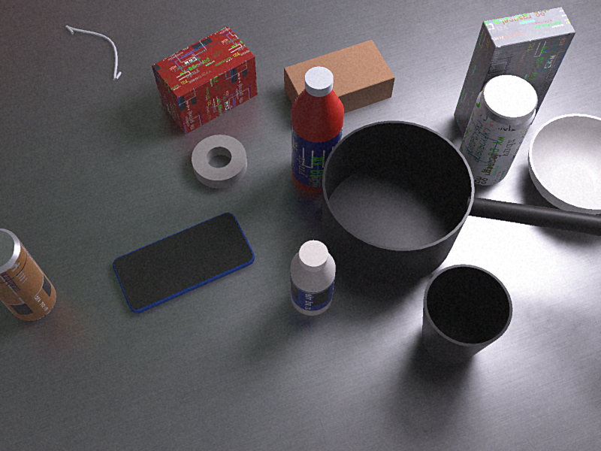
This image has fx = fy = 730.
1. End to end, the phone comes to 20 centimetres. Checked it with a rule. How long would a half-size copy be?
That would be 10 centimetres.
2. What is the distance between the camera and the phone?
It's 110 centimetres away.
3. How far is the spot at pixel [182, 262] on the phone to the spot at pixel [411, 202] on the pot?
I get 37 centimetres.
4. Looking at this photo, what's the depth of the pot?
It's 116 centimetres away.
